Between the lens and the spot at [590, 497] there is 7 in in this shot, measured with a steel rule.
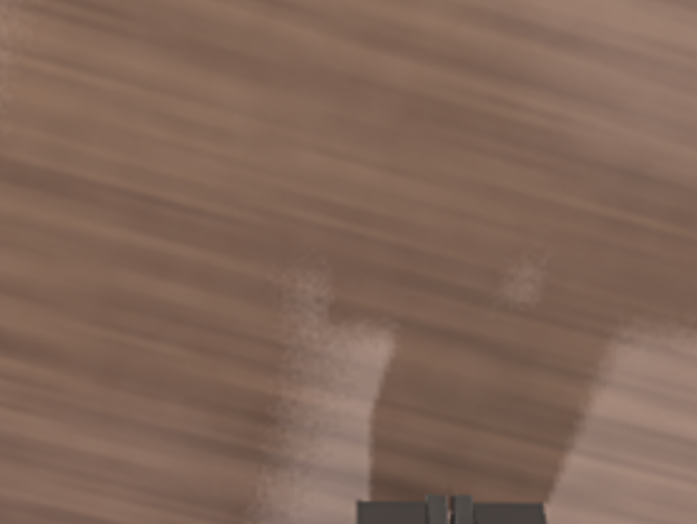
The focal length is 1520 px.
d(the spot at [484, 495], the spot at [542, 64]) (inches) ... 2
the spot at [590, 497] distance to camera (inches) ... 7
